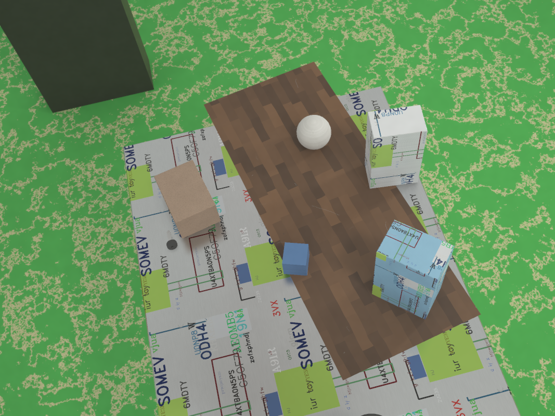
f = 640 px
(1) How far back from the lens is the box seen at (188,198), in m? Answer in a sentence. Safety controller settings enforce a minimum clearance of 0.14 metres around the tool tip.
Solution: The distance between the lens and the box seen at (188,198) is 1.15 m.
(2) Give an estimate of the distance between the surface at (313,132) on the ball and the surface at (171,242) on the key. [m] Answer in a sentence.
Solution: The distance from the surface at (313,132) on the ball to the surface at (171,242) on the key is 0.333 m.
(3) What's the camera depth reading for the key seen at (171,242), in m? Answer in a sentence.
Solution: The distance from the camera to the key seen at (171,242) is 1.172 m.
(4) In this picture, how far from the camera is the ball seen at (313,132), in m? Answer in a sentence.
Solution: The z-distance from the camera to the ball seen at (313,132) is 1.202 m.
